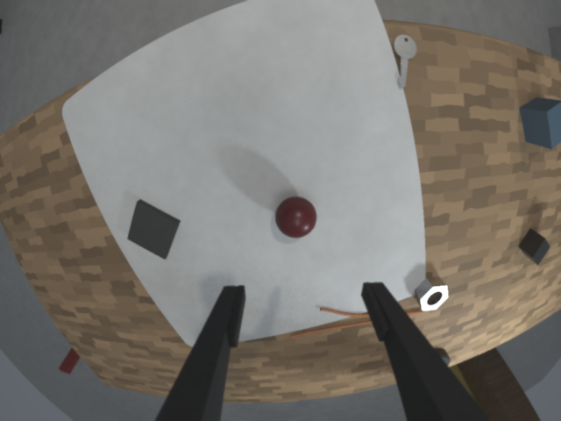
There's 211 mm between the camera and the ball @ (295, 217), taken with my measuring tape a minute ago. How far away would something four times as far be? That would be 844 mm.
